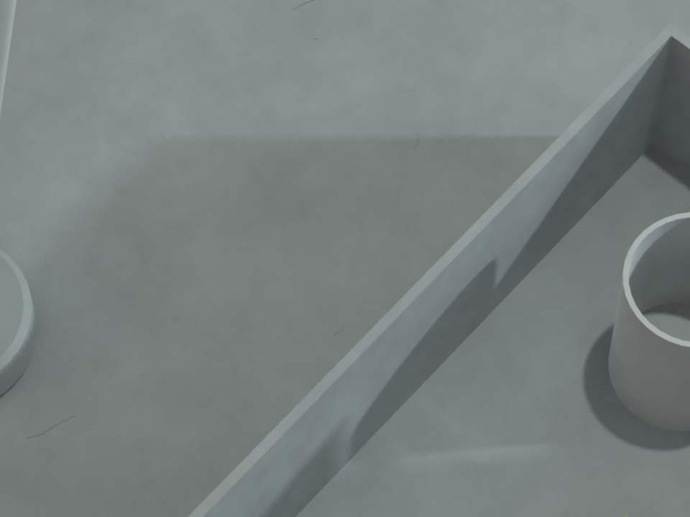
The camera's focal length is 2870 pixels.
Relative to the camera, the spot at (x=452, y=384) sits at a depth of 1.56 metres.
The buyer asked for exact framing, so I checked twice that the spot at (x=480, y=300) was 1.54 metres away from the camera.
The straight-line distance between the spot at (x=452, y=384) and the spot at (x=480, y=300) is 0.05 metres.
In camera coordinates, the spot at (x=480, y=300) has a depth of 1.54 metres.
